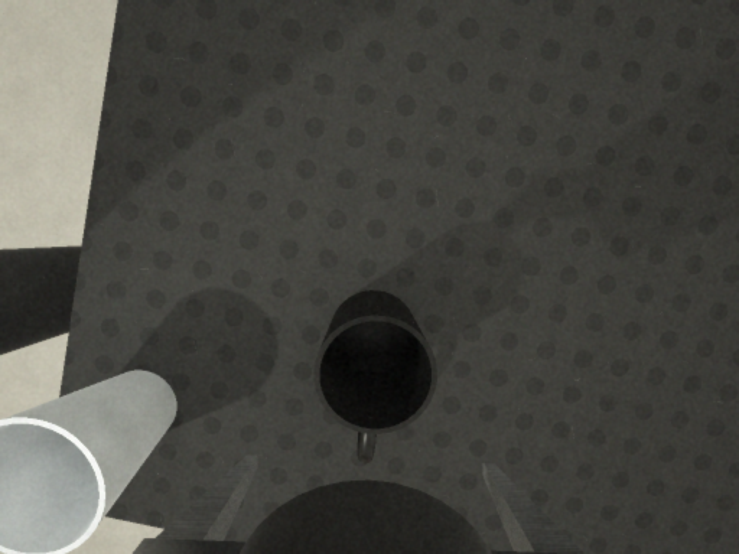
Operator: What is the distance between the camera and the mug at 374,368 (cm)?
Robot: 28.2 centimetres
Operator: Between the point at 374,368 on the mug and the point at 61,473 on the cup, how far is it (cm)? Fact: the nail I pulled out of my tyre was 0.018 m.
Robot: 21.7 centimetres
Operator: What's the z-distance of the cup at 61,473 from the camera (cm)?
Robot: 24 centimetres
